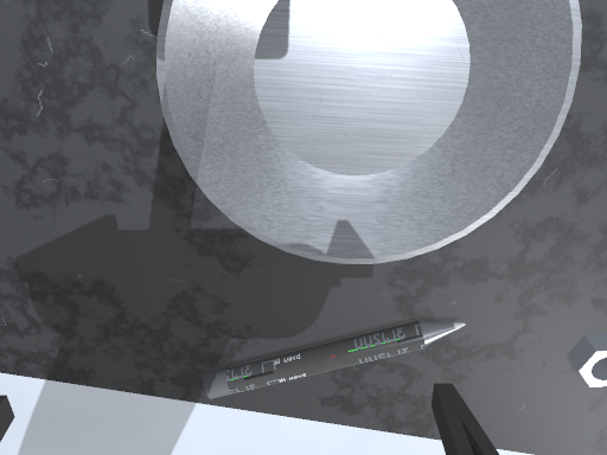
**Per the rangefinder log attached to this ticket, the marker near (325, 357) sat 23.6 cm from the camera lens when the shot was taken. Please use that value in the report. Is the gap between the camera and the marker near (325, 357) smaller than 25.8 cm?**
Yes.

